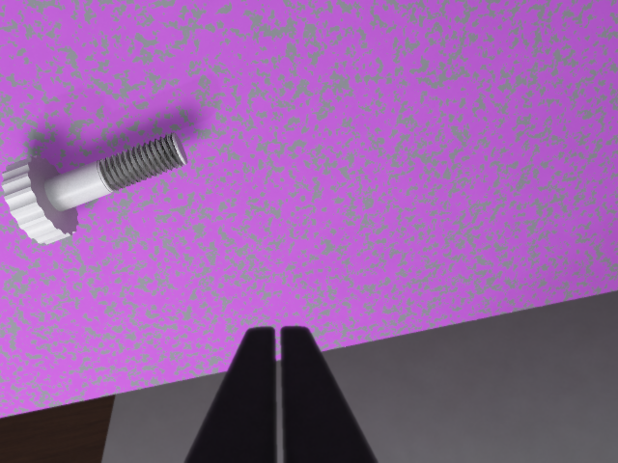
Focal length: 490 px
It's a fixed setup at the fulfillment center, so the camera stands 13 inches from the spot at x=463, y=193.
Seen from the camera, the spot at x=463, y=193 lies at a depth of 13 inches.
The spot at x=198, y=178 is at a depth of 11 inches.
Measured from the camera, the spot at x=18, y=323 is 12 inches away.
